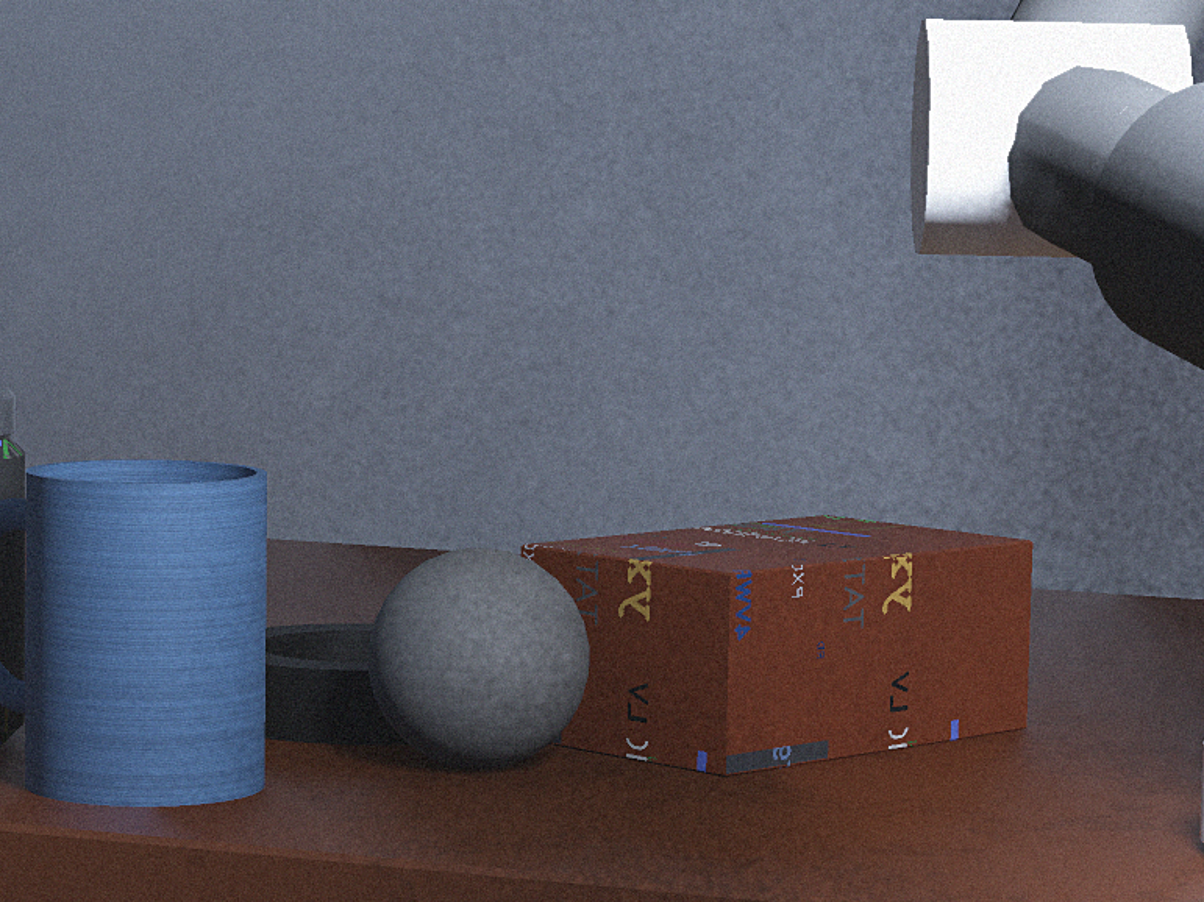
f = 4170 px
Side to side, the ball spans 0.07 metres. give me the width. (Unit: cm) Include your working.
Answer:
Physical size ≈ 7.0 cm (your figure)
No estimate is needed, so the answer is 7.0 cm.
